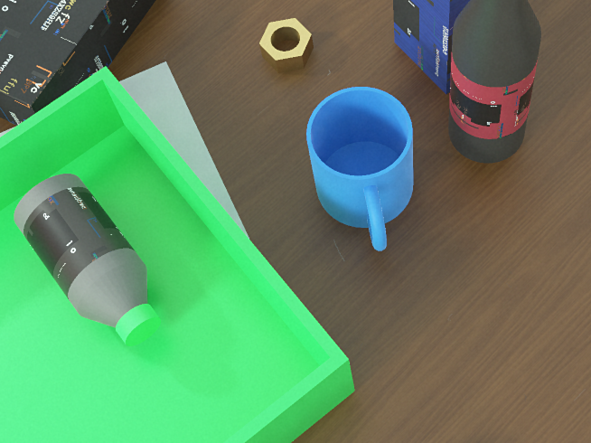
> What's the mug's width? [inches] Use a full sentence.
For the mug, the width is 2.9 in.
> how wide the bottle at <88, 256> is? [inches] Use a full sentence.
The width across the bottle at <88, 256> works out to 2.3 in.
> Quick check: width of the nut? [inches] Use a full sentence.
Edge to edge, the nut spans 1.7 in.
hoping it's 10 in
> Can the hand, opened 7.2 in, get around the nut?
yep
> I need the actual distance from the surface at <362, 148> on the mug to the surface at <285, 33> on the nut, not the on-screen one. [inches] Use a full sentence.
The surface at <362, 148> on the mug and the surface at <285, 33> on the nut are 5 in apart.
